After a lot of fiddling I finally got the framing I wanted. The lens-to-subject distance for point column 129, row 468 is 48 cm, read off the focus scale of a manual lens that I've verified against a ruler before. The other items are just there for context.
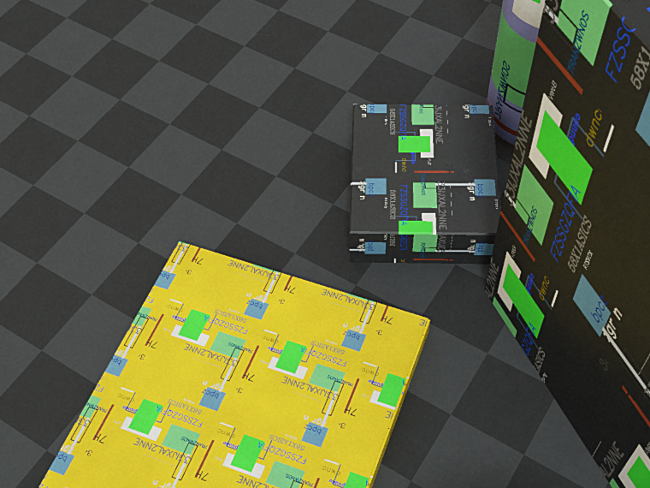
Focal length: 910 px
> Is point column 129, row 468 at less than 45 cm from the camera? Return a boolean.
false
